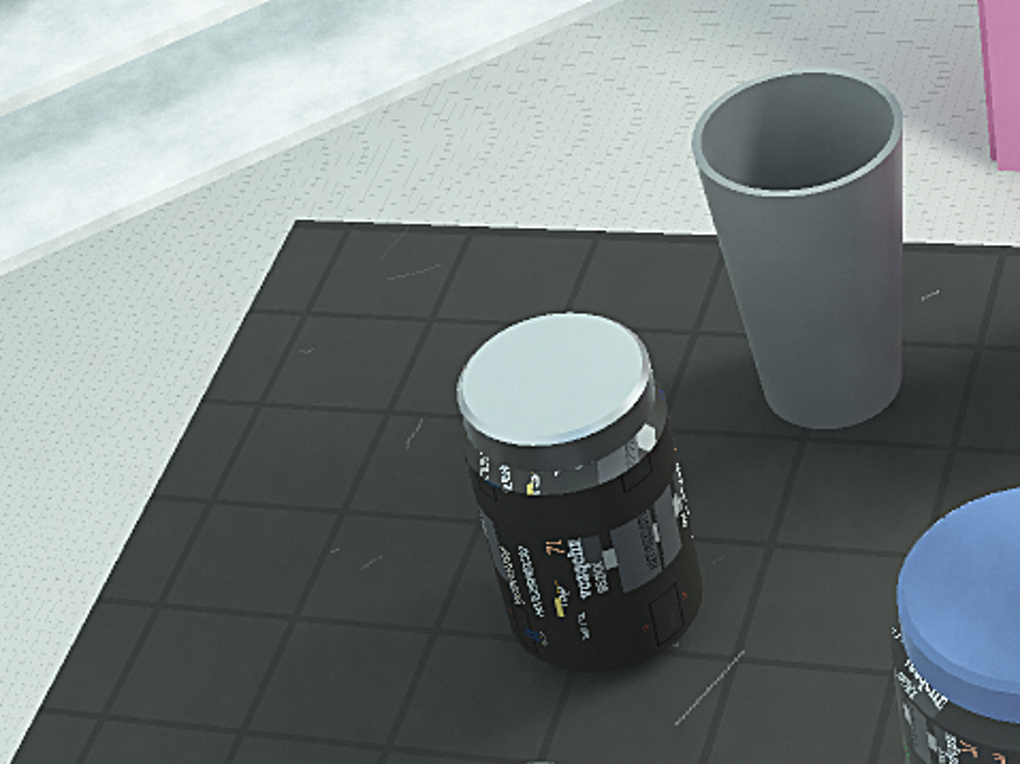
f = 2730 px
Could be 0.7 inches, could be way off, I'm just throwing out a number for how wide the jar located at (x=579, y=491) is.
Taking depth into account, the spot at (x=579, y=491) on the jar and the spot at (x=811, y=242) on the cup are 4.9 inches apart.
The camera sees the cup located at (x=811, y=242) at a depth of 34.4 inches.
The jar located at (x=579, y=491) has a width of 2.5 inches.
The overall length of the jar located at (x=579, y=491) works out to 4.5 inches.
